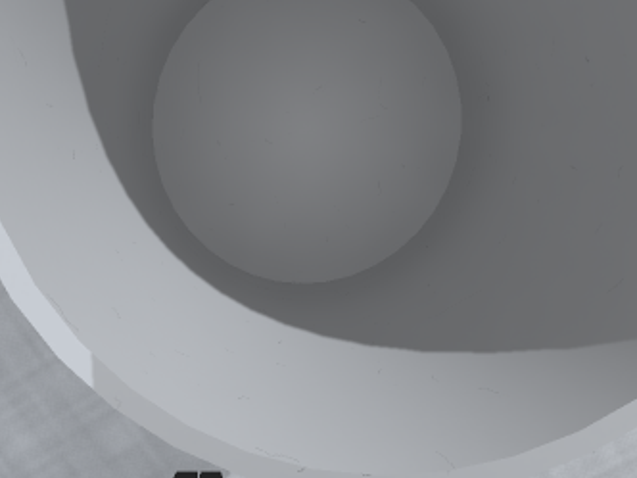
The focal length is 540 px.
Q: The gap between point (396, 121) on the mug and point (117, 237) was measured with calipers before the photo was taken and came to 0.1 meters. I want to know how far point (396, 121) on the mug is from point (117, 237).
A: 0.1 meters
